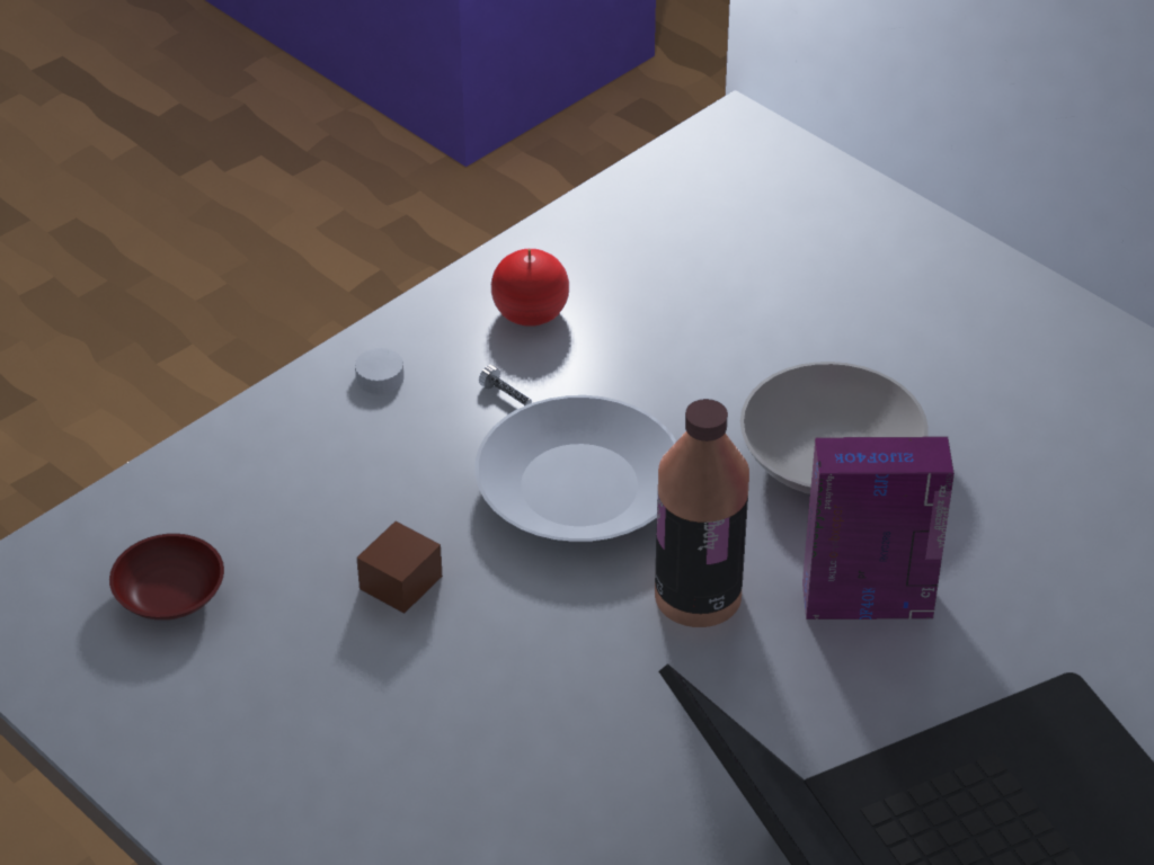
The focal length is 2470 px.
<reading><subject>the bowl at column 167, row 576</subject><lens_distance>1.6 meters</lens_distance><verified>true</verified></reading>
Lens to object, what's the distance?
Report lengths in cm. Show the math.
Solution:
Depth ≈ 160.0 cm, as given
So the depth is 160.0 cm.
